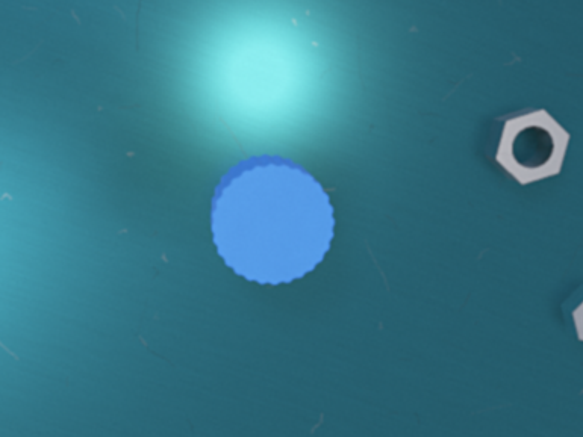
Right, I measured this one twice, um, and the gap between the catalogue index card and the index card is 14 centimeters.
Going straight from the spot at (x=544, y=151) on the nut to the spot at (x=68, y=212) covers 12 centimeters.
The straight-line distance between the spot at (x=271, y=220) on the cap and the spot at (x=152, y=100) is 4 centimeters.
